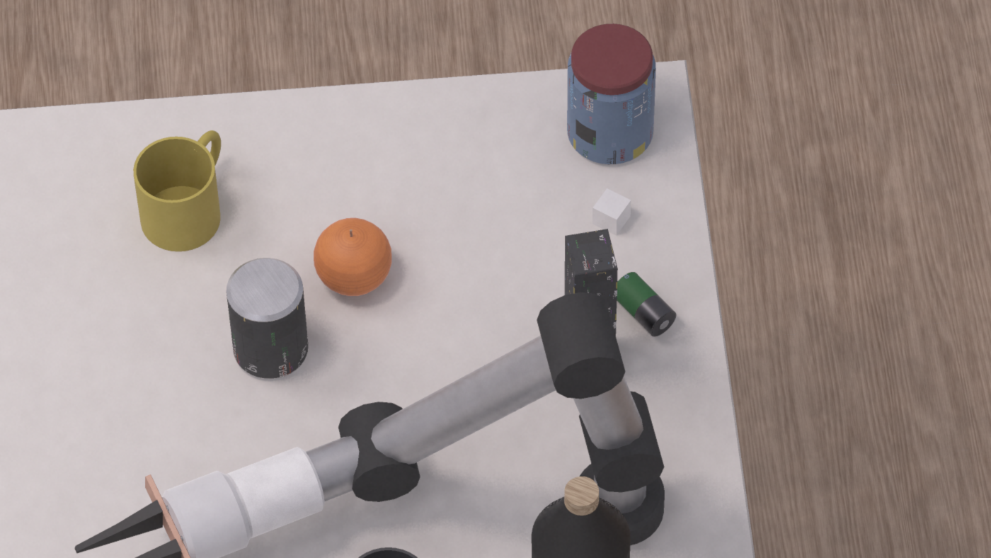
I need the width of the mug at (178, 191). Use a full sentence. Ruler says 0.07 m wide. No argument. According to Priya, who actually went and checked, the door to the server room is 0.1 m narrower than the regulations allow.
Width-wise, the mug at (178, 191) comes in at 0.07 m.

